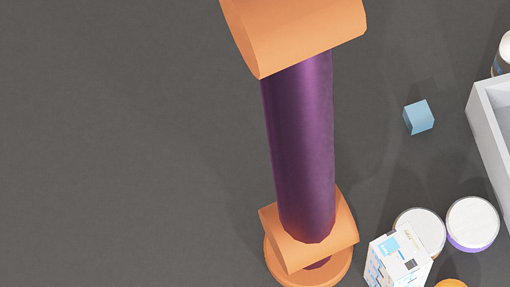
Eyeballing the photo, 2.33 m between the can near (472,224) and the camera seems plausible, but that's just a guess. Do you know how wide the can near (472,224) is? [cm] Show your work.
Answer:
Distance from the camera: about 187.6 cm
Opposite edges: (447, 212), (496, 236)
Apparent span = sqrt((496 - 447)^2 + (236 - 212)^2) = 55 px
Focal length: about 1200 px
Real span = distance from the camera * apparent span / focal length = 187.6 * 55 / 1200 = 8.6 cm
